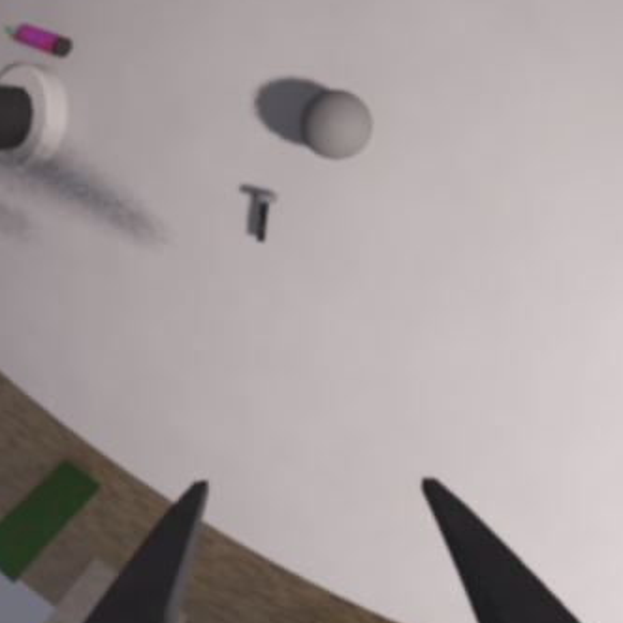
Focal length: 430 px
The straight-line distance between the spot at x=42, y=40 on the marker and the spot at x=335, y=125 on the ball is 0.244 metres.
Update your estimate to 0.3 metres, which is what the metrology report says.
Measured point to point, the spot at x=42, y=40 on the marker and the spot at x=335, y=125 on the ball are 0.3 metres apart.
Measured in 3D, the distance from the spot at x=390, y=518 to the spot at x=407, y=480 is 0.056 metres.
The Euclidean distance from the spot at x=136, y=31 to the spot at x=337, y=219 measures 0.241 metres.
